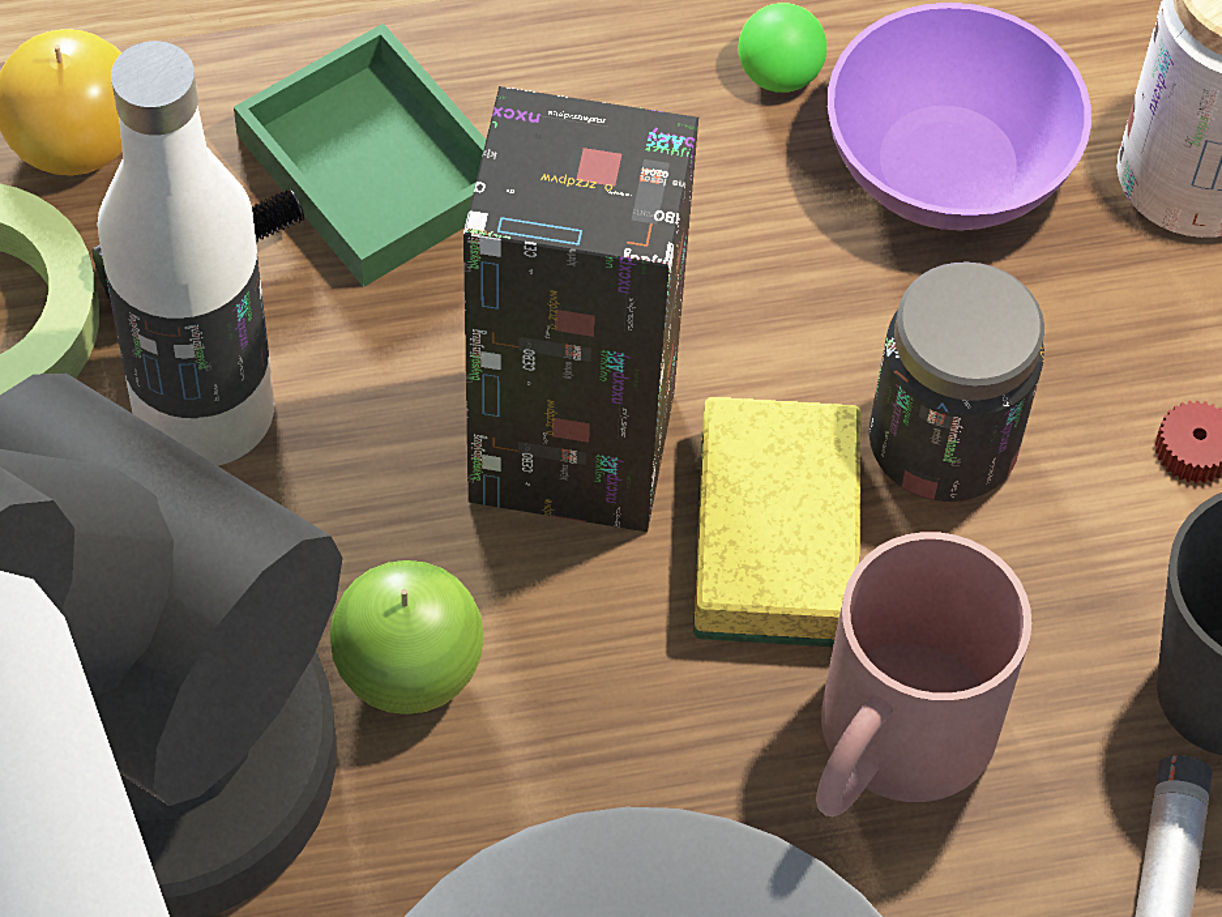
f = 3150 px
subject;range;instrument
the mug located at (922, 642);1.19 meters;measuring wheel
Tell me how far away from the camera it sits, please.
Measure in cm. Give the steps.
Depth = 119.0 cm (from the question)
There's nothing to calculate: the depth is 119.0 cm.
